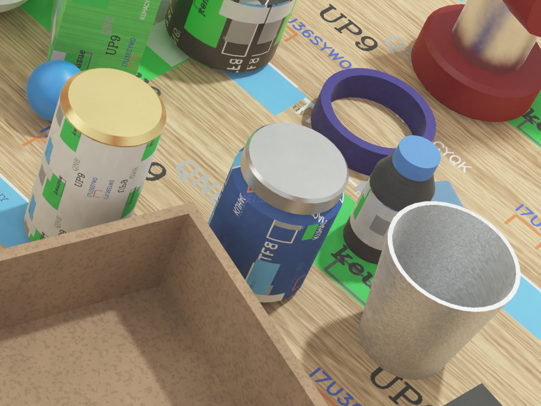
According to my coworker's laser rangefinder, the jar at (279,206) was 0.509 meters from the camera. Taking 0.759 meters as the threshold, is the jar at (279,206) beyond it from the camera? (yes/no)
No.
